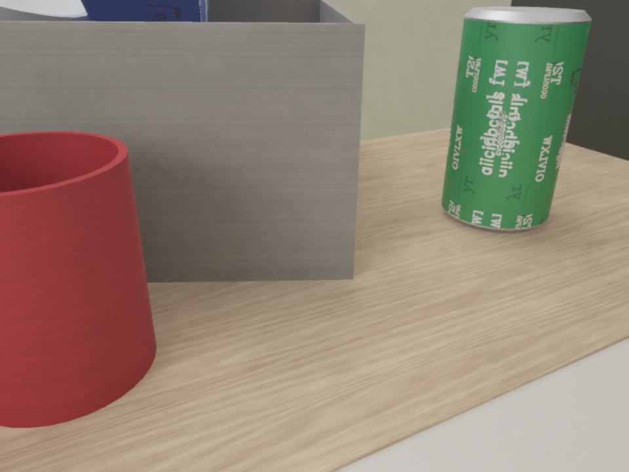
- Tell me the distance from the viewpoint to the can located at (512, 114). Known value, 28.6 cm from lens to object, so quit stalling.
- 28.6 cm.
